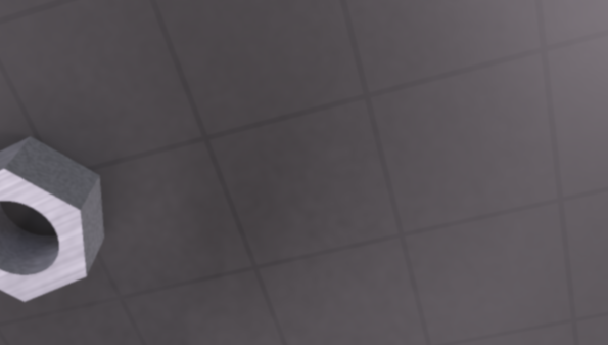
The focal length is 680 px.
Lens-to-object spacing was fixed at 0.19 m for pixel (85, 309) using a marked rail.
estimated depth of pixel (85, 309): 0.19 m
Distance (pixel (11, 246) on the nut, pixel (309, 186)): 0.08 m
